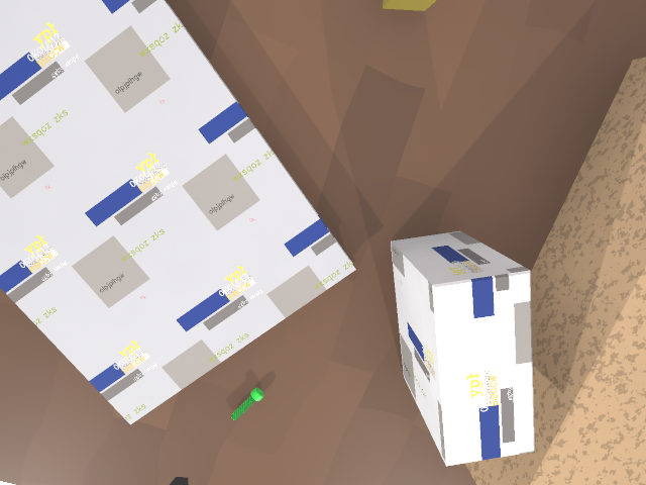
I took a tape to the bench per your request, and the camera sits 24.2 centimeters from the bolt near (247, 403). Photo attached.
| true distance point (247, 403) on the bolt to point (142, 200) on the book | 11.6 centimeters. |
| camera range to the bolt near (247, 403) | 24.2 centimeters. |
